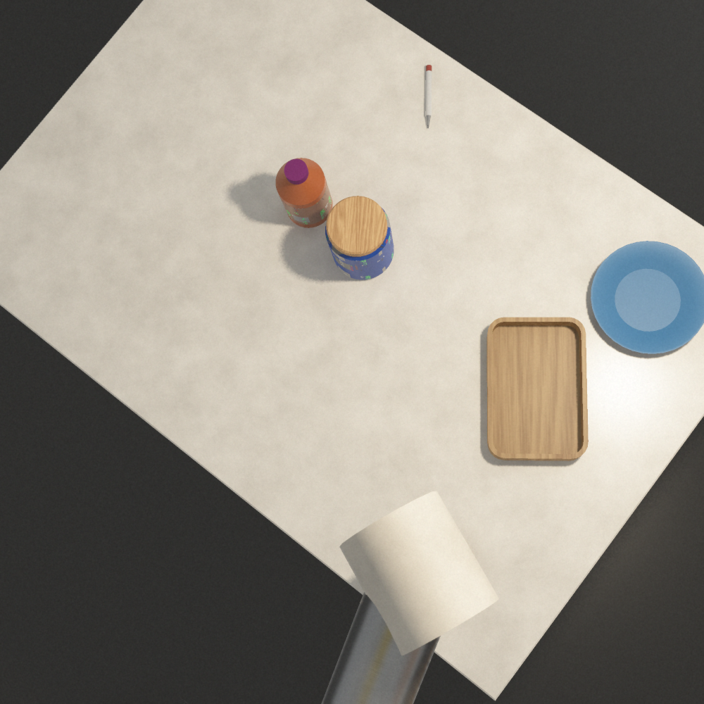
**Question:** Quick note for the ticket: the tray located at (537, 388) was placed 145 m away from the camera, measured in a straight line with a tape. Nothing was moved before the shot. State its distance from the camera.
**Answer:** Roughly 145 cm. The 145 m figure must have the wrong number or unit.

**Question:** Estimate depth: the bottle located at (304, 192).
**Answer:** 141.7 cm.

